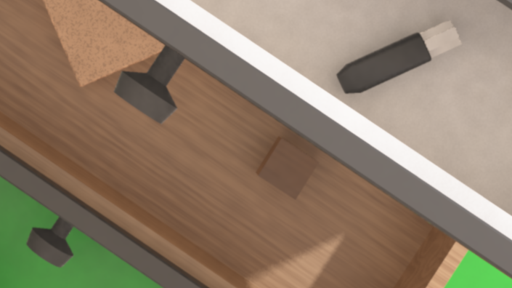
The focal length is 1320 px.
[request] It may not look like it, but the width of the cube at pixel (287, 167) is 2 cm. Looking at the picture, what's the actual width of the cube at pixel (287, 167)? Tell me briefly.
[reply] 2 cm wide.
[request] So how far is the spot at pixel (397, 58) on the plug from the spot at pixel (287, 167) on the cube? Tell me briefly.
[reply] I get 14 cm.
